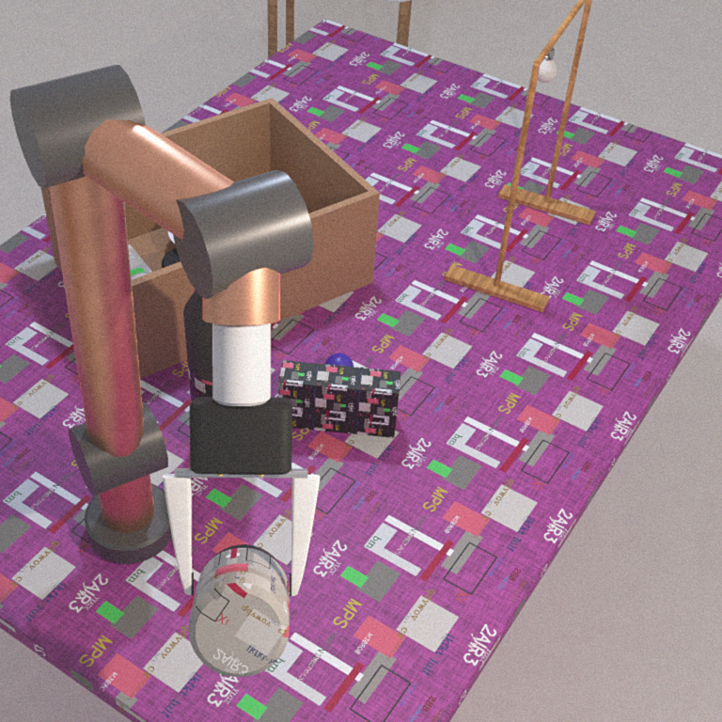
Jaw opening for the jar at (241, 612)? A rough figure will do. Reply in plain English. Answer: Around 8cm across.
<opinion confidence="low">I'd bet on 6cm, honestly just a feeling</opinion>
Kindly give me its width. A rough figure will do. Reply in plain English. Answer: About 8cm.
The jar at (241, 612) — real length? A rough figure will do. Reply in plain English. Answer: I make the jar at (241, 612) about 12cm.
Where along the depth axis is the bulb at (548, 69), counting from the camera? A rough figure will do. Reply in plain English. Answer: Close to 147cm.
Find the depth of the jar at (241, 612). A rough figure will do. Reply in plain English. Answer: About 89cm.
